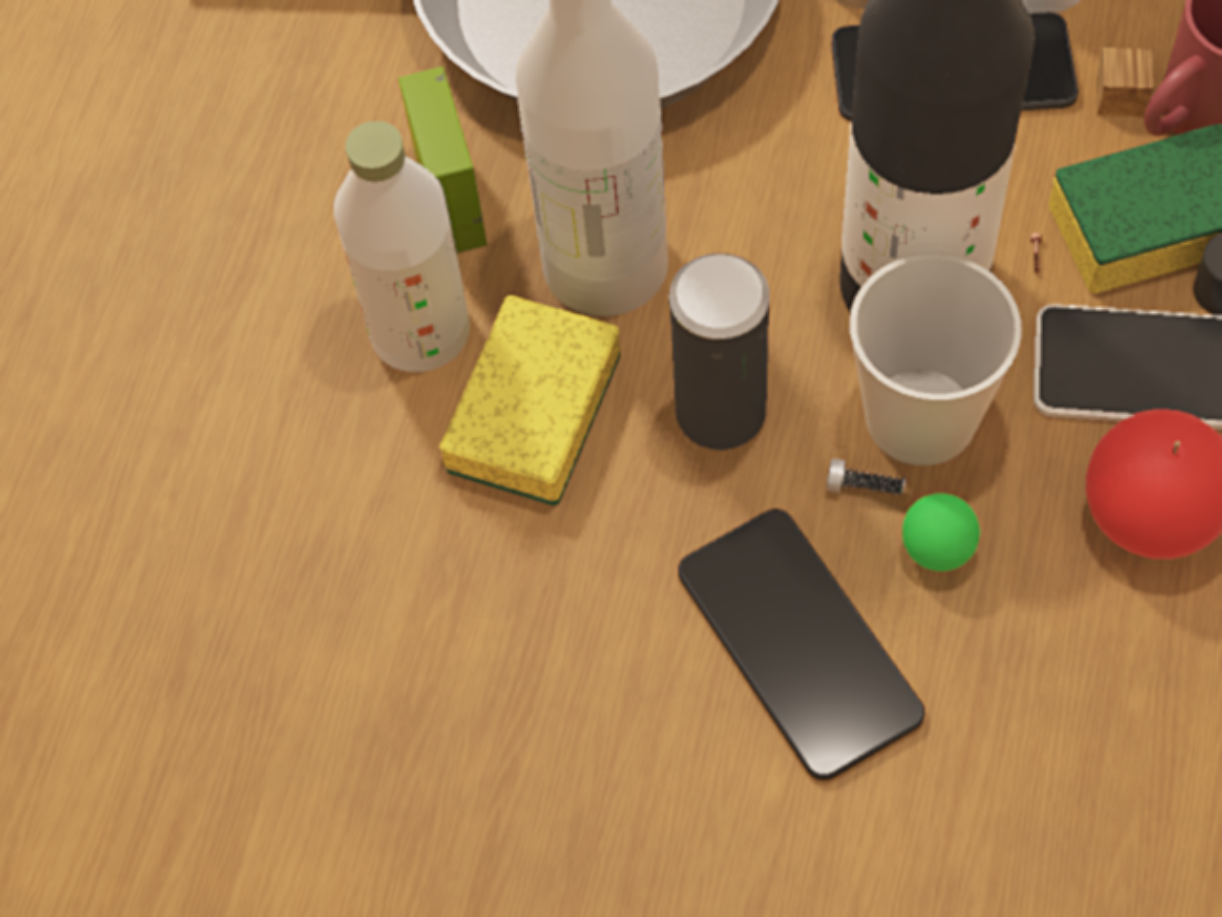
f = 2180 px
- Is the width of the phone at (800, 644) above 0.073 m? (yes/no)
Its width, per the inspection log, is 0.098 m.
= Yes.
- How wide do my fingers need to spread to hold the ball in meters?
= 0.055
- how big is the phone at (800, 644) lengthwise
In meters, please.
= 0.2
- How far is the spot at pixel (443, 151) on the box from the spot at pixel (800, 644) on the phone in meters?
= 0.467
